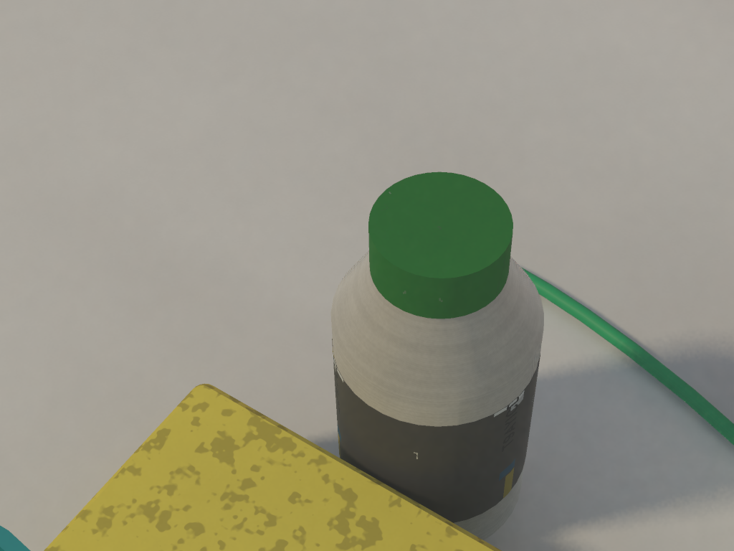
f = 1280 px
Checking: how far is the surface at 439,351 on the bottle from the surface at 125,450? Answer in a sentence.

Measured point to point, the surface at 439,351 on the bottle and the surface at 125,450 are 4.5 in apart.

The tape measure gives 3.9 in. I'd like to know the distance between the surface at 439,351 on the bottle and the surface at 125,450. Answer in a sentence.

The vector from the surface at 439,351 on the bottle to the surface at 125,450 has a length of 3.9 in.

